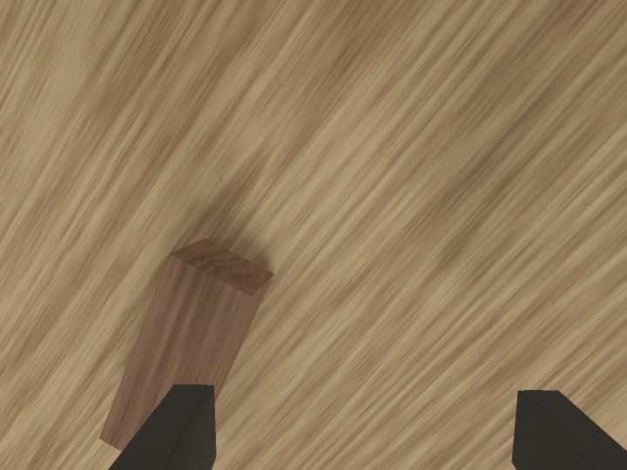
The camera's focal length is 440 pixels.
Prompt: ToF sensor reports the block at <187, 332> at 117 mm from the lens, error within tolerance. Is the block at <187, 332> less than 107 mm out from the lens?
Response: no

